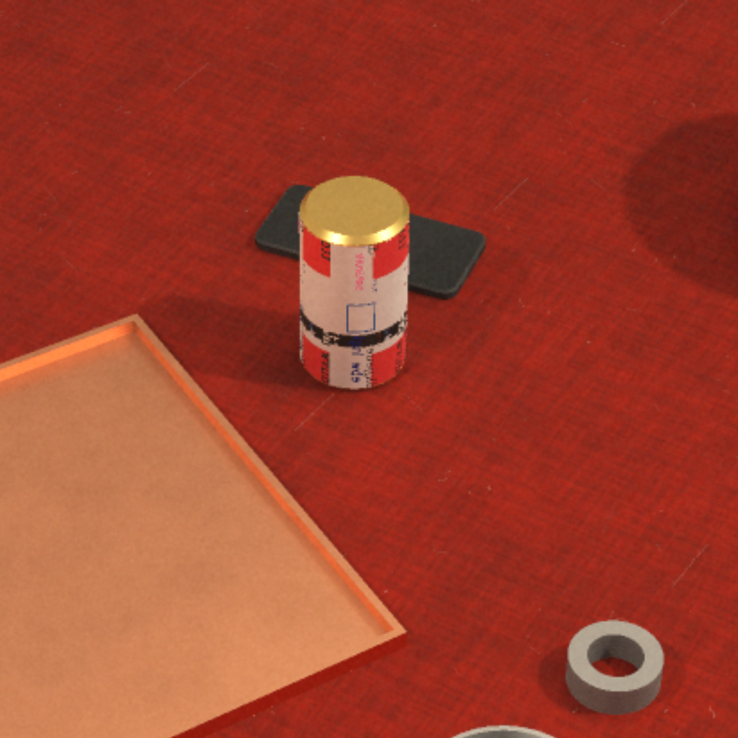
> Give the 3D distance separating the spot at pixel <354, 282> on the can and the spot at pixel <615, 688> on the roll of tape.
0.31 m
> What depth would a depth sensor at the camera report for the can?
1.64 m
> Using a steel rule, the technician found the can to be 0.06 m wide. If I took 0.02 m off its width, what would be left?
0.04 m
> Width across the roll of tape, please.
0.05 m
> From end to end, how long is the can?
0.12 m
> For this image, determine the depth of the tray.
1.47 m
